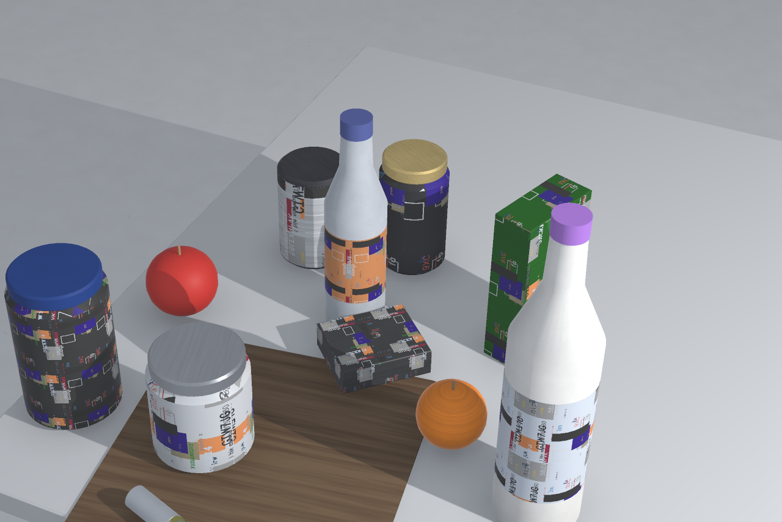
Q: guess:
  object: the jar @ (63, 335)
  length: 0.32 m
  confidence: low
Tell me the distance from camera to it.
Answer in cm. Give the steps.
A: Actual size: about 16.7 cm
Endpoints: (50, 244), (74, 428)
Apparent size = sqrt((74 - 50)^2 + (428 - 244)^2) = 186 px
Focal length: about 1340 px
Depth = focal length * actual size / apparent size = 1340 * 16.7 / 186 = 120.3 cm
